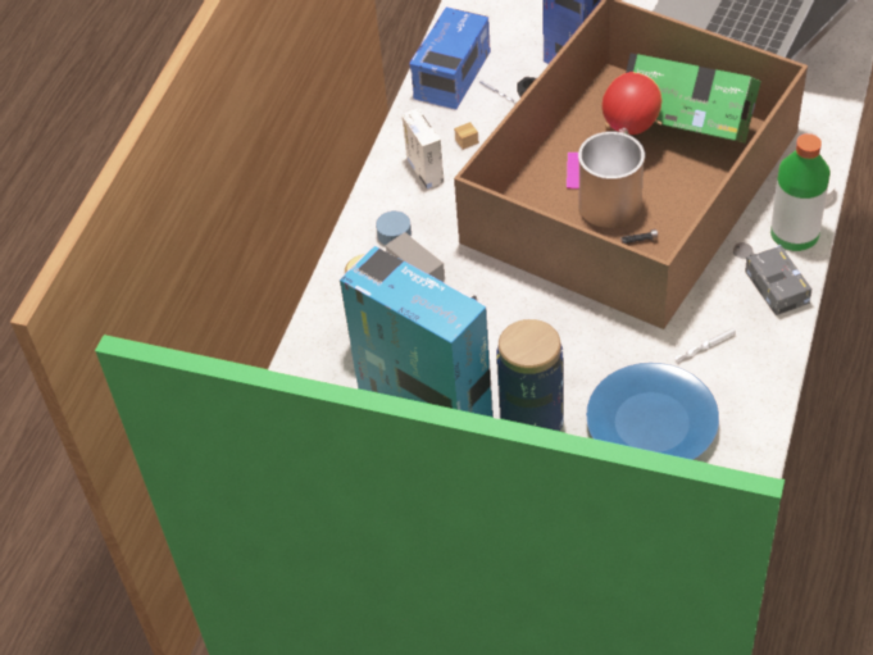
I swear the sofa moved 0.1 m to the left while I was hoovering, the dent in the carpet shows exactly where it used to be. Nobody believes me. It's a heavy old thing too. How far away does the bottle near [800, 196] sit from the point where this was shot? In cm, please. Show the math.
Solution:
Physical span ≈ 6.3 cm
Edges: (775, 188), (826, 196)
Apparent span = √((826 - 775)² + (196 - 188)²) = 52 px
Focal length ≈ 1620 px
Depth = focal length × physical span / apparent span = 1620 × 6.3 / 52 = 196.3 cm
